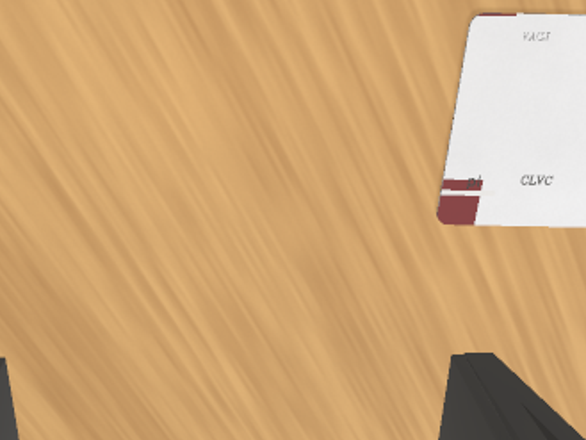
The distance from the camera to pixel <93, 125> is 17.7 cm.
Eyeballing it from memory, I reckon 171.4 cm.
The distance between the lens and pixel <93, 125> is 17.7 cm.
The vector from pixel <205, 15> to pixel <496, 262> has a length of 10.3 cm.
